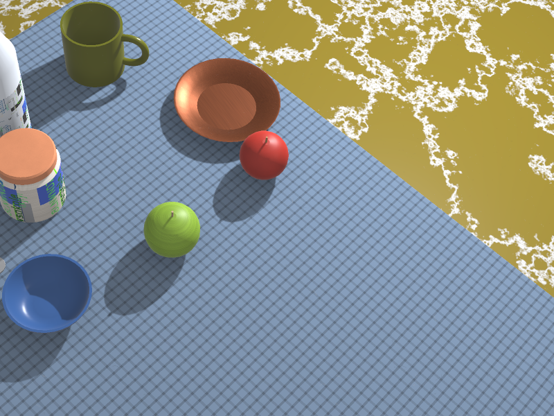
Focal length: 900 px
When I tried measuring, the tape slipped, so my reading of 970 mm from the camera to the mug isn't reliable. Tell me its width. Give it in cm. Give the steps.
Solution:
Depth ≈ 121.8 cm
Endpoints: (65, 61), (122, 25)
Size in pixels = sqrt((122 - 65)^2 + (61 - 25)^2) = 67 px
Real size = depth * size in pixels / focal length = 121.8 * 67 / 900 = 9.1 cm
